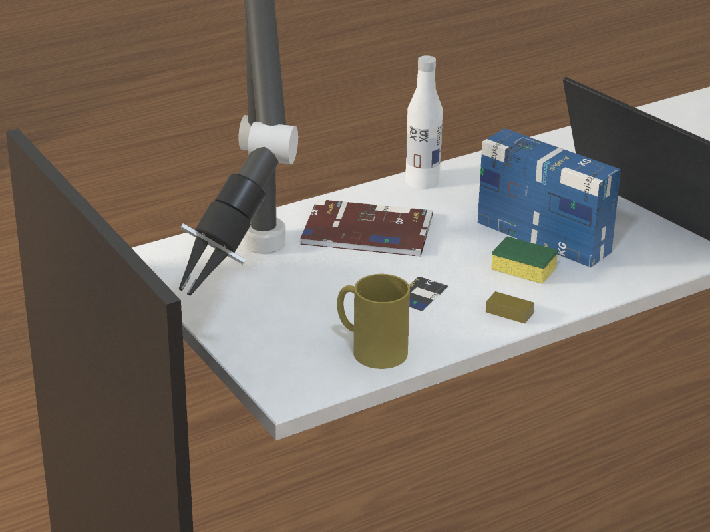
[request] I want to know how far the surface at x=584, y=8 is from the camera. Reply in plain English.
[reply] It's 5.17 meters away.
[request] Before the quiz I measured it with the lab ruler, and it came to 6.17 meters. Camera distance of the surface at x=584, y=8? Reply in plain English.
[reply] That's 6.17 meters.
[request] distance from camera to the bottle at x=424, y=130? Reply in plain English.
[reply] It's 3.24 meters away.
